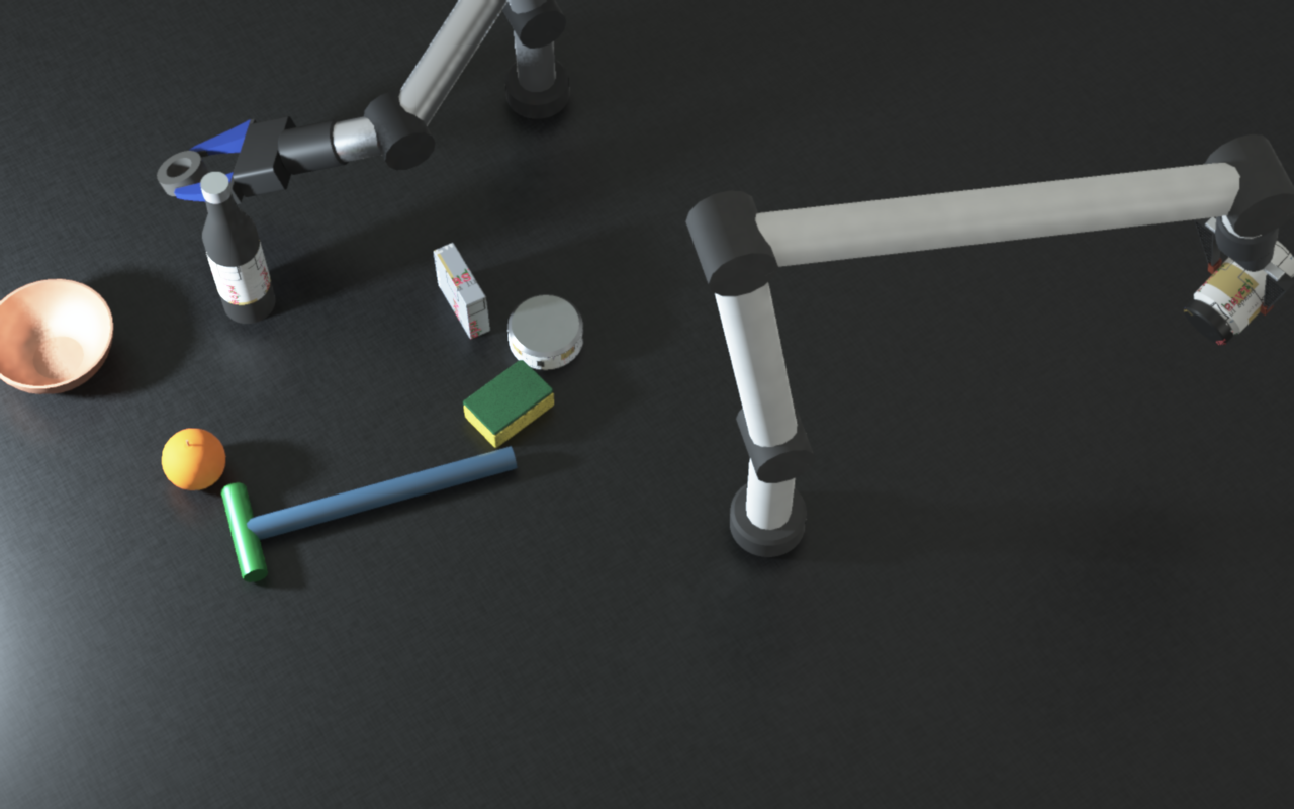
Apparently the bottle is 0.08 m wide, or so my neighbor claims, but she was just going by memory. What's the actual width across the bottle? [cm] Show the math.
Distance from the camera ≈ 237.6 cm
Opposite edges: (207, 255), (259, 239)
Apparent size = √((259 - 207)² + (255 - 239)²) = 54 px
Focal length ≈ 2160 px
Physical size = distance from the camera · apparent size / focal length = 237.6 · 54 / 2160 = 5.9 cm
